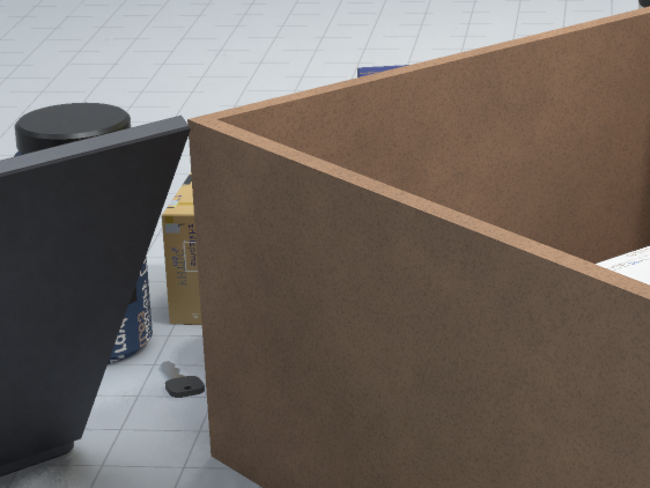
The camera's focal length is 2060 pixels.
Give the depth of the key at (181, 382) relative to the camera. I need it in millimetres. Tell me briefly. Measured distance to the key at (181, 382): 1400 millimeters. The camera is 1400 millimeters from the key at (181, 382).
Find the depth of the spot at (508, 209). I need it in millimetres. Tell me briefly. That's 1382 millimeters.
